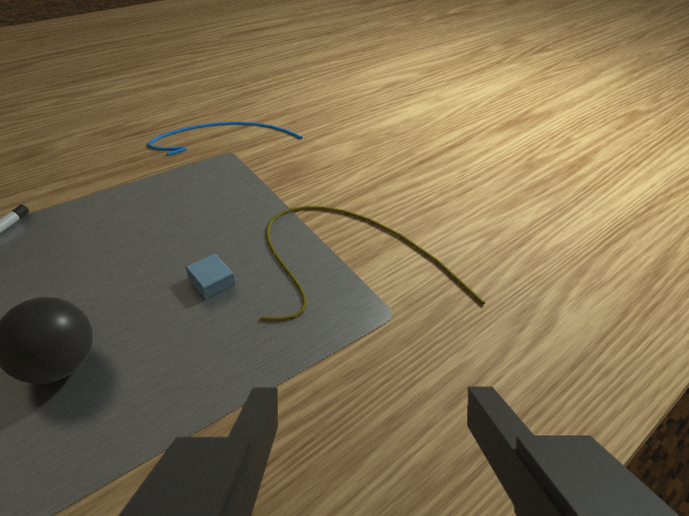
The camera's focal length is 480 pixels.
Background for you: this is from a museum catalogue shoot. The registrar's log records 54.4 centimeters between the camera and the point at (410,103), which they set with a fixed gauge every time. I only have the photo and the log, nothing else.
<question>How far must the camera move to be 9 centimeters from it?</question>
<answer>45.4 centimeters.</answer>
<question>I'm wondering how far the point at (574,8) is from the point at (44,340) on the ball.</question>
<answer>93.5 centimeters.</answer>
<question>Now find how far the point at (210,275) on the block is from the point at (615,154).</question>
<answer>41.3 centimeters.</answer>
